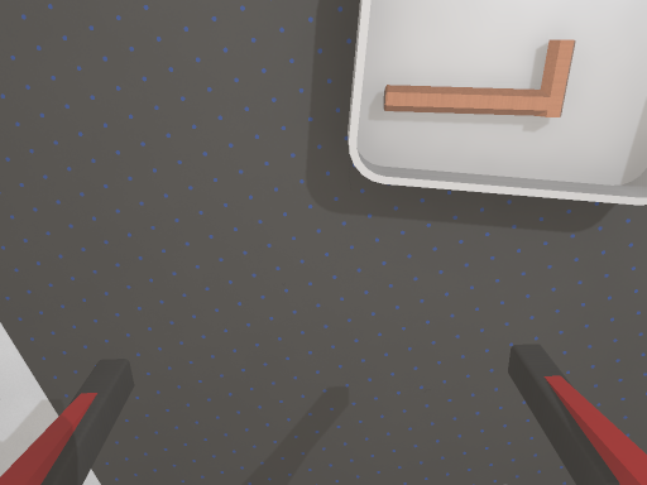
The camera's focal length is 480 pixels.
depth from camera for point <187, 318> Approximately 194 millimeters.
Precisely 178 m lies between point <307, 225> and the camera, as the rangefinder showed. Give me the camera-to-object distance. Roughly 178 millimeters. The 178 m figure must have the wrong number or unit.
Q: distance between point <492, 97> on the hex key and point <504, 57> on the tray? Approximately 15 millimeters.
